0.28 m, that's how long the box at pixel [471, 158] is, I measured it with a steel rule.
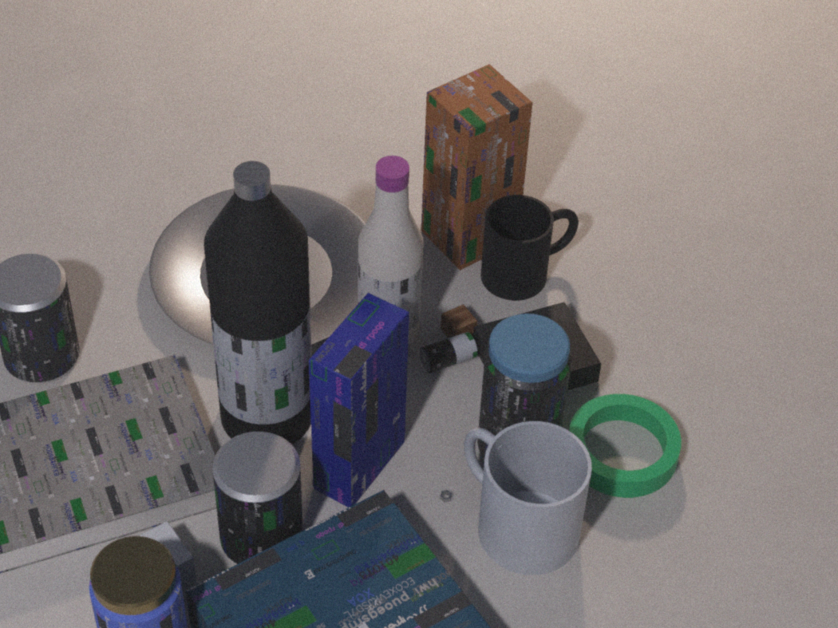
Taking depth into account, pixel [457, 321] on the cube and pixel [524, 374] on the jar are 0.29 m apart.
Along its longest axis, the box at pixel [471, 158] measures 0.28 m.
